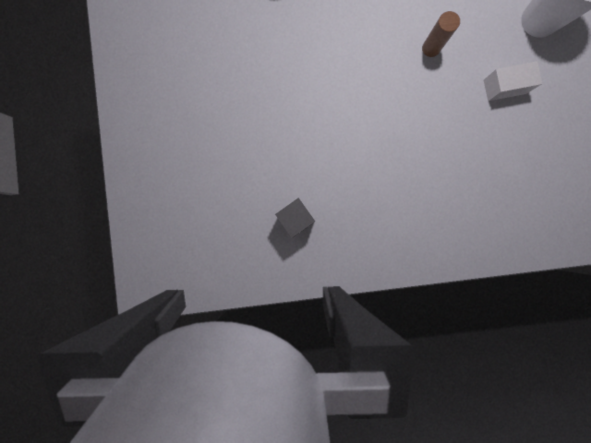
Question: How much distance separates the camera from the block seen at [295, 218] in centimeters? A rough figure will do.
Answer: 37 centimeters

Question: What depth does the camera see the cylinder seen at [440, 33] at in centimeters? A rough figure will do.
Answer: 37 centimeters

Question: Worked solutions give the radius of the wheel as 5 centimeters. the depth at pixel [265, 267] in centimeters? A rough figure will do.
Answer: 41 centimeters

